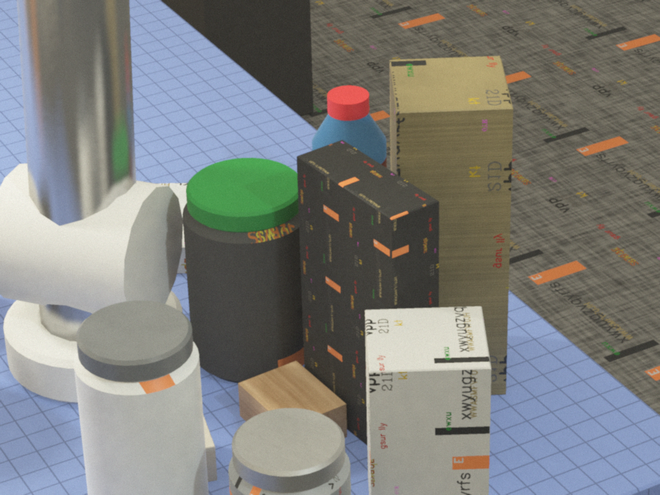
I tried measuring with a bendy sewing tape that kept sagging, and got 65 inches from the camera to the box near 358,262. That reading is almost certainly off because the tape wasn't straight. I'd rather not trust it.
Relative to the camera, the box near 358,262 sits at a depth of 49 inches.
